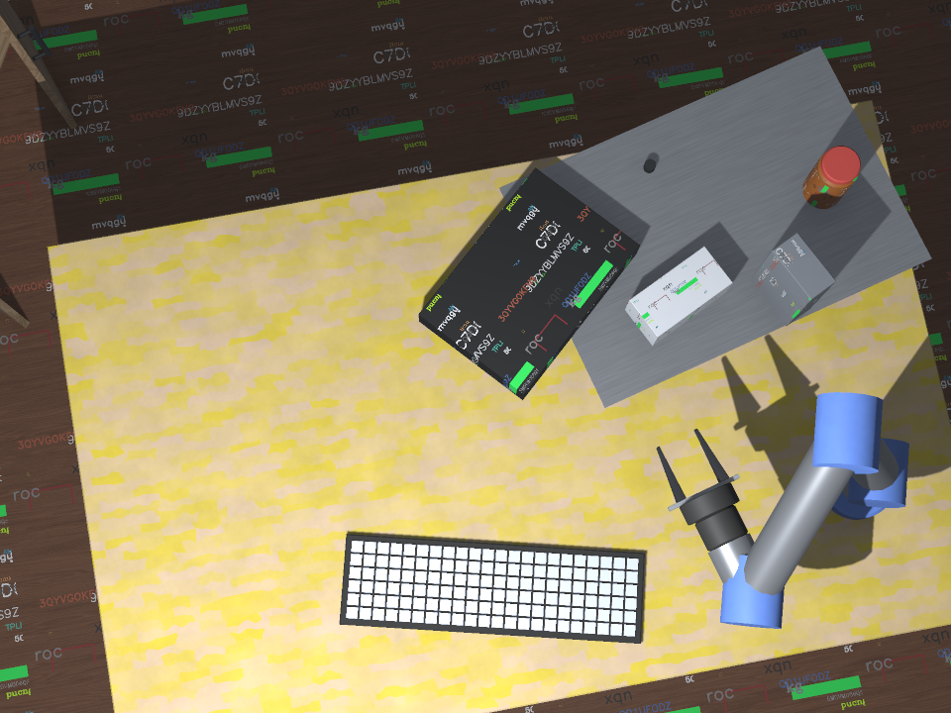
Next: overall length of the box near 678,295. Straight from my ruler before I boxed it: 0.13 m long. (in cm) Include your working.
True size ≈ 13.0 cm, as given
There's nothing to calculate: the length is 13.0 cm.
